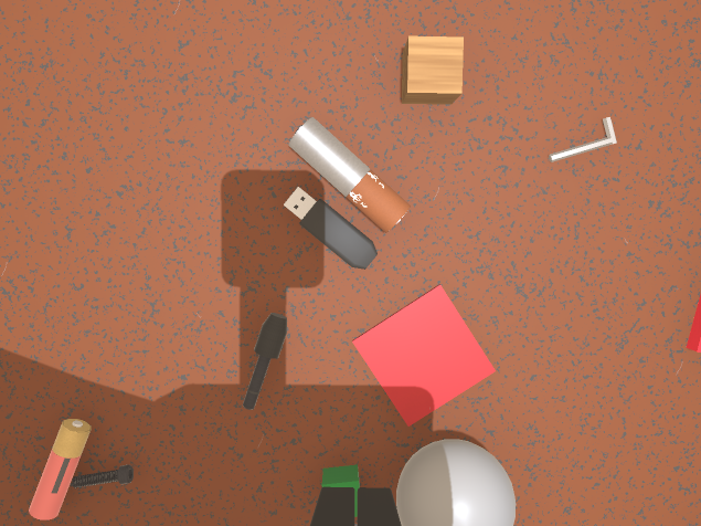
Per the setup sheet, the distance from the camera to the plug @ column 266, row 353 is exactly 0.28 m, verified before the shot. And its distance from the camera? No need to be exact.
0.28 m.
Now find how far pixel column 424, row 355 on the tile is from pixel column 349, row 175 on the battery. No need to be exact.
0.1 m.
